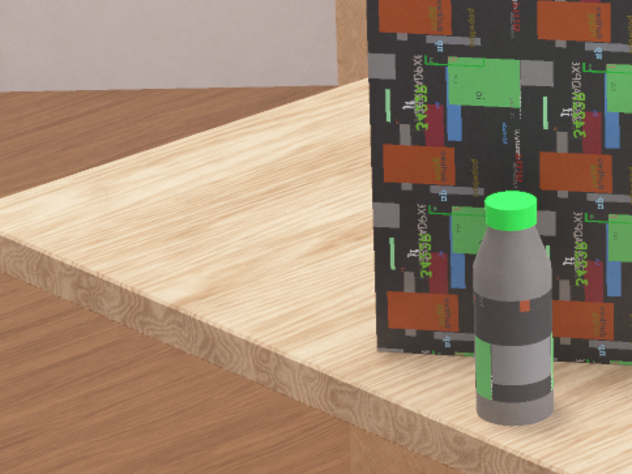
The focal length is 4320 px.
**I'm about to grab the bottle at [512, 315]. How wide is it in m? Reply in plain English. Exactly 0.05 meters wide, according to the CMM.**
0.05 meters

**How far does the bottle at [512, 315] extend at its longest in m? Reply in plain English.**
0.15 meters.

